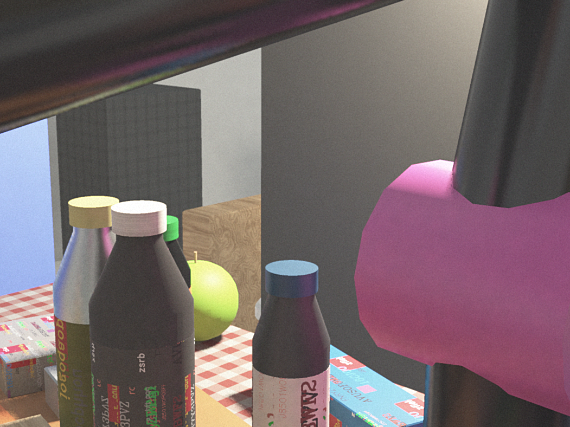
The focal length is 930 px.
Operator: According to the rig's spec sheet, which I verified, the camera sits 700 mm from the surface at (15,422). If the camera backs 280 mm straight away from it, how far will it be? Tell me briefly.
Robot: That comes to 980 mm.
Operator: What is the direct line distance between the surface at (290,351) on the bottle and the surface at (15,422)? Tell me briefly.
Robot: 233 mm
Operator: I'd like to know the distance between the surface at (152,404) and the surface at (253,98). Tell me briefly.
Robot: I get 3836 mm.
